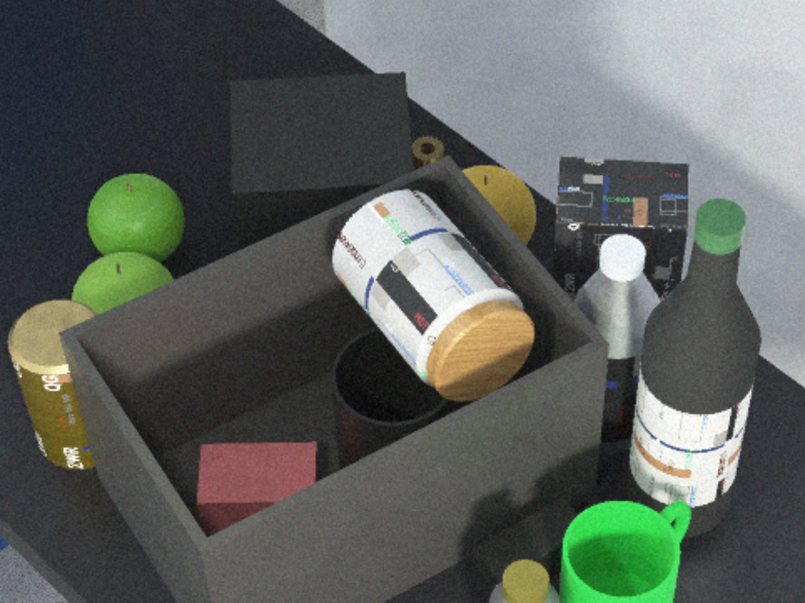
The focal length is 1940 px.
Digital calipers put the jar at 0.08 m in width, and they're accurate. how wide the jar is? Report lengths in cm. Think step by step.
Physical size = 8.0 cm, as given
So the width is 8.0 cm.
